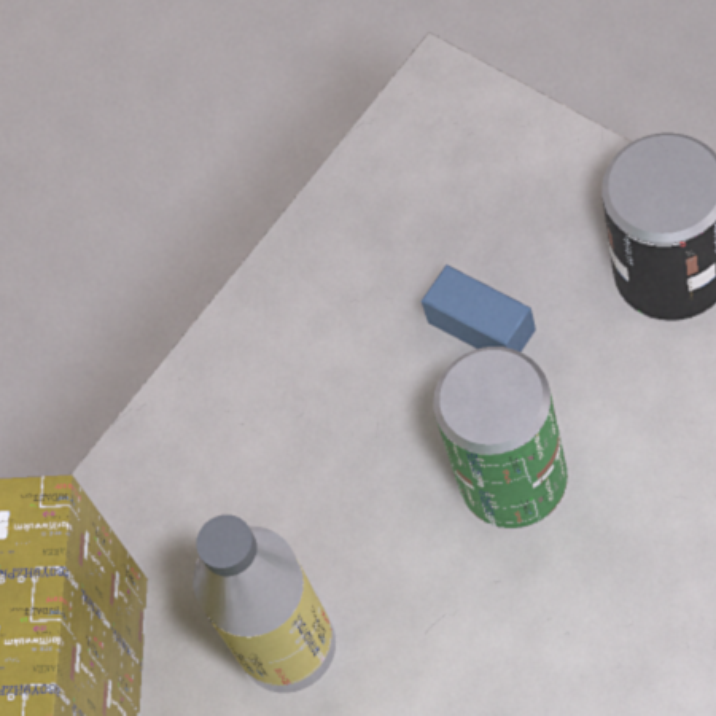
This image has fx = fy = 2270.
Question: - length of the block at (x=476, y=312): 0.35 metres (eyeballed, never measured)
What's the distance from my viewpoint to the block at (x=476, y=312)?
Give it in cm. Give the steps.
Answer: Physical span ~ 6.8 cm
Opposite edges: (429, 289), (527, 340)
Span in pixels = sqrt((527 - 429)**2 + (340 - 289)**2) = 110 px
Depth = focal length * physical span / span in pixels = 2270 * 6.8 / 110 = 140.3 cm
